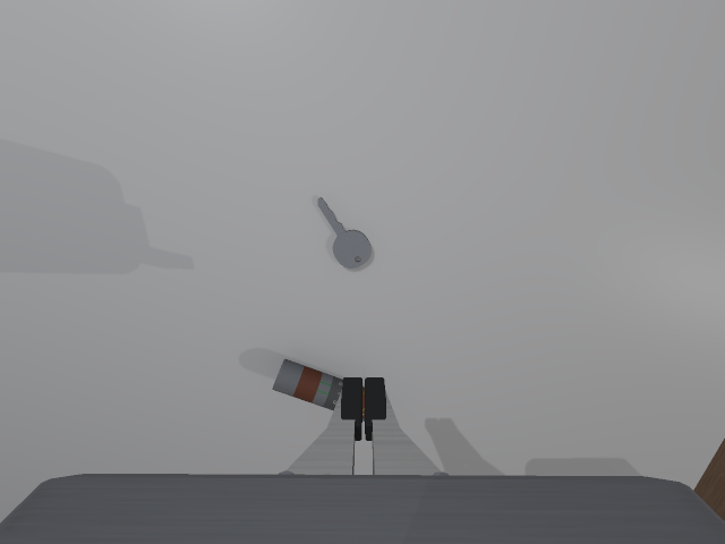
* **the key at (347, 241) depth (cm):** 19.1
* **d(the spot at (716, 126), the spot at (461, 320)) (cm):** 17.2
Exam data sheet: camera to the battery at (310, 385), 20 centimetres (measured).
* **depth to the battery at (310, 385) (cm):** 20
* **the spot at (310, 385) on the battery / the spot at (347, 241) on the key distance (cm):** 9.4
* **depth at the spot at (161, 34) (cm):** 15.8
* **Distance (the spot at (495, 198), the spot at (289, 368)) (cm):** 16.2
